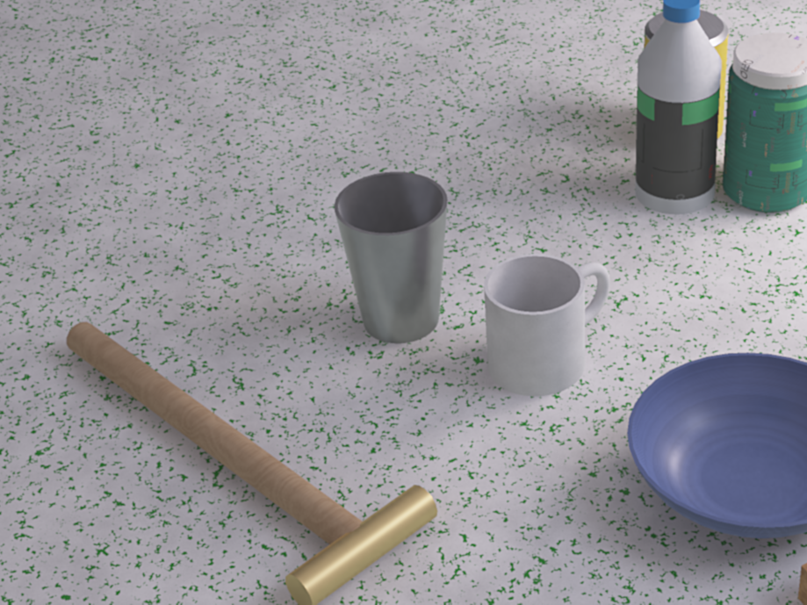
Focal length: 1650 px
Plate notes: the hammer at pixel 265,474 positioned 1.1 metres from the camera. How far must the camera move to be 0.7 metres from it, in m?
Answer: 0.4 metres
